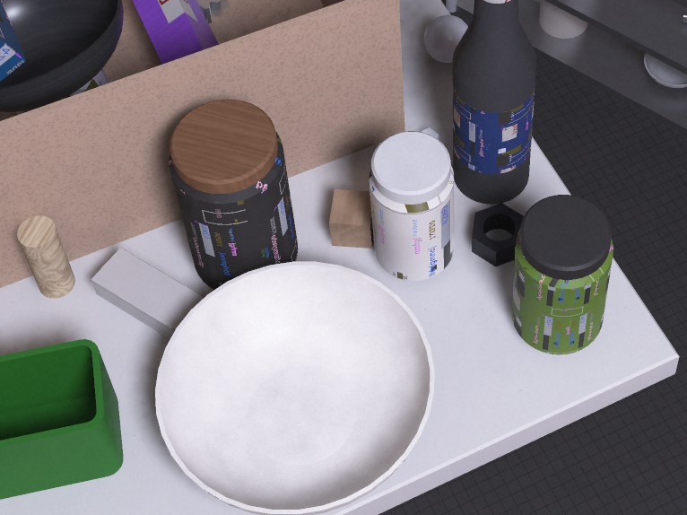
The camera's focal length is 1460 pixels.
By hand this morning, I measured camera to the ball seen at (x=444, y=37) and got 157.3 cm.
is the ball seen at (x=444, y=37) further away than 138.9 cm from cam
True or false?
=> True
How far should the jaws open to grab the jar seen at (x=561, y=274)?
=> 8.6 cm
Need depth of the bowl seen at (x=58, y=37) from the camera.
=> 149.3 cm
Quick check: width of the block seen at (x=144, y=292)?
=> 4.9 cm
